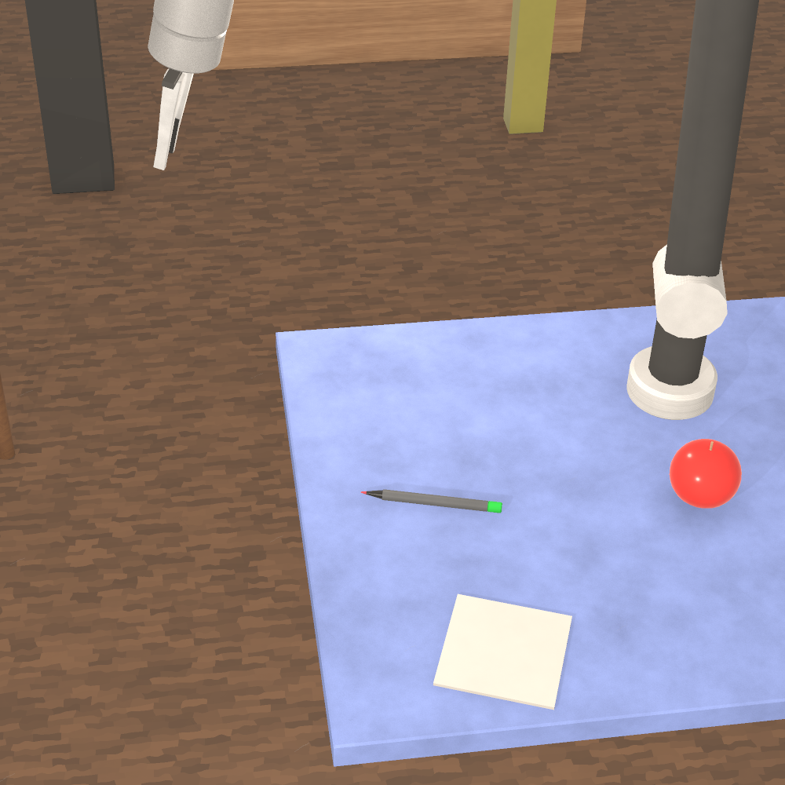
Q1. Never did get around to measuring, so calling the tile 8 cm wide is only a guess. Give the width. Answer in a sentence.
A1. Edge to edge, the tile spans 11 cm.

